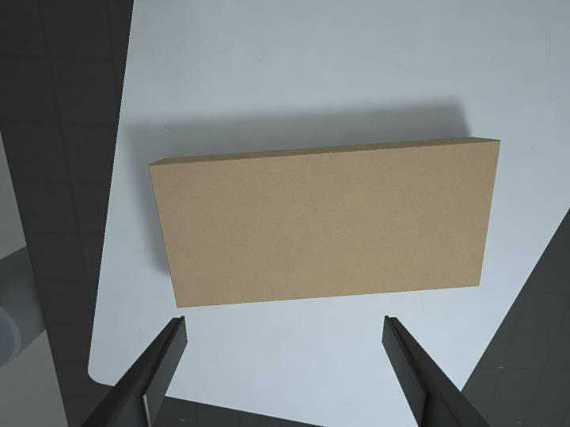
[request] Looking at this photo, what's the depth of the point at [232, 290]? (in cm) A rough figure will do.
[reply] Looks like 26 cm.
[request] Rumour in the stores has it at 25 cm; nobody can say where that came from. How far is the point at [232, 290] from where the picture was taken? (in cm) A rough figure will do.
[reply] About 26 cm.
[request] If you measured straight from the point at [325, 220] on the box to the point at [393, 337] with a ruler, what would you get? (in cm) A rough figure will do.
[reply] approx 13 cm
